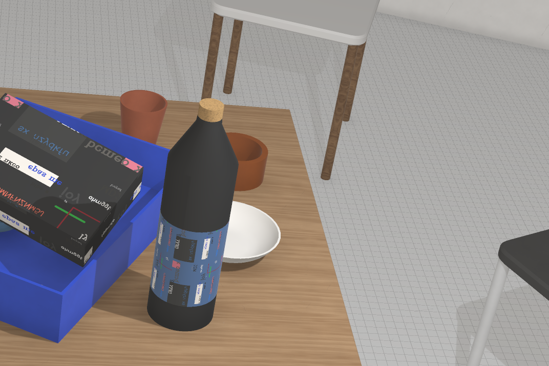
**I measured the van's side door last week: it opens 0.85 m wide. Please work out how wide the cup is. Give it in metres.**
0.07

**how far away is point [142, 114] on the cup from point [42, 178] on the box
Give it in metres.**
0.3

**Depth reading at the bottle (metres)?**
1.69

